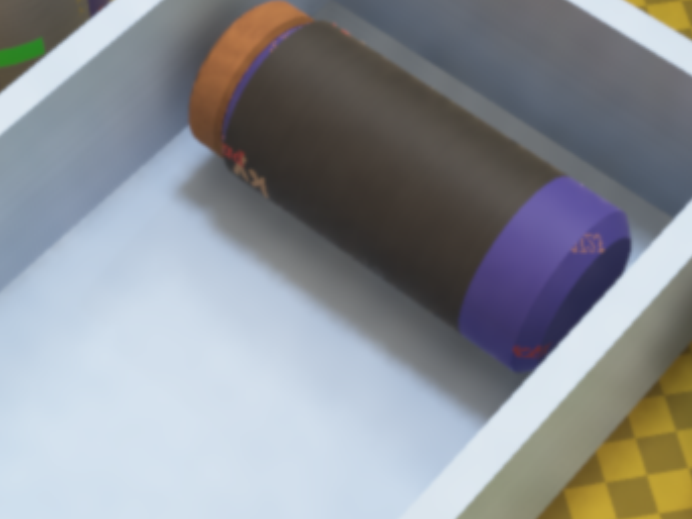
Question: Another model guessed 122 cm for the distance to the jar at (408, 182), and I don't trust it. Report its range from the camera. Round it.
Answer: 58 cm.

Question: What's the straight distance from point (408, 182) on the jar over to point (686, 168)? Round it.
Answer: 10 cm.

